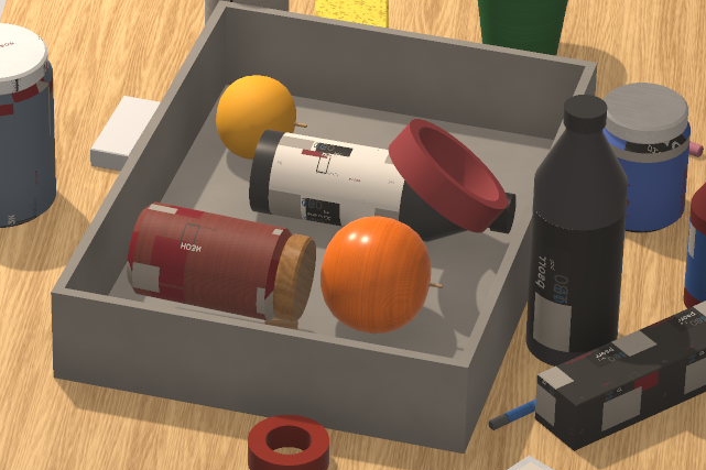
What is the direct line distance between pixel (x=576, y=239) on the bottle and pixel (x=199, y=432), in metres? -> 0.29 metres
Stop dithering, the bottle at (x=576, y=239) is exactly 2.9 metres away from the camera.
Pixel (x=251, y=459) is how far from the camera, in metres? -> 2.86 metres
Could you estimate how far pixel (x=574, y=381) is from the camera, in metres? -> 2.89 metres
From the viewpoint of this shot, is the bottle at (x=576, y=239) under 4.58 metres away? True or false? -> true
